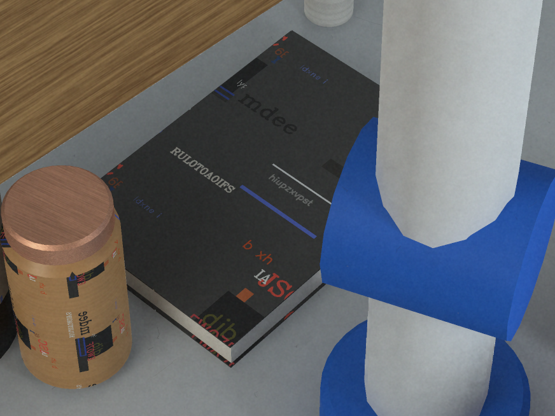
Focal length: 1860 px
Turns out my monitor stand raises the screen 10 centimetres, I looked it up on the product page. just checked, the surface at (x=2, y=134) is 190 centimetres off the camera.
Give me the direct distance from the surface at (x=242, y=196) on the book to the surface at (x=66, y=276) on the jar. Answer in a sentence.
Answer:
As the crow flies, the surface at (x=242, y=196) on the book to the surface at (x=66, y=276) on the jar is 14.9 centimetres.
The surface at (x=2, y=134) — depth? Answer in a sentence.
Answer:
Seen from the camera, the surface at (x=2, y=134) lies at a depth of 190 centimetres.
